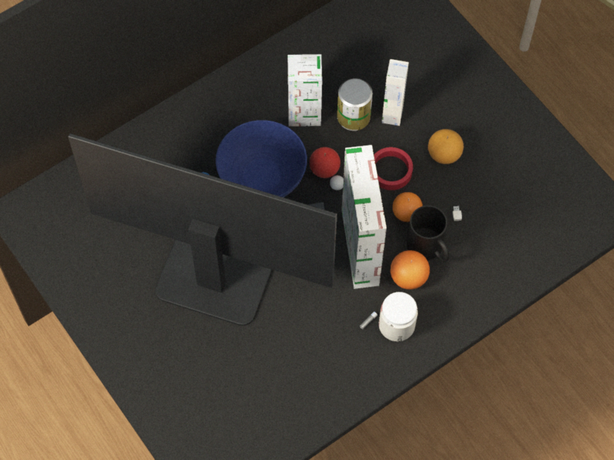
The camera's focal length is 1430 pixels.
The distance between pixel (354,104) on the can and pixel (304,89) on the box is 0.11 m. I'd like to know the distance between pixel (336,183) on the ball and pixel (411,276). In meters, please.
I get 0.27 m.

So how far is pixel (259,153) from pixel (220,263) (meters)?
It comes to 0.33 m.

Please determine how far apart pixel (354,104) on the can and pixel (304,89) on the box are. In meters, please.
It comes to 0.11 m.

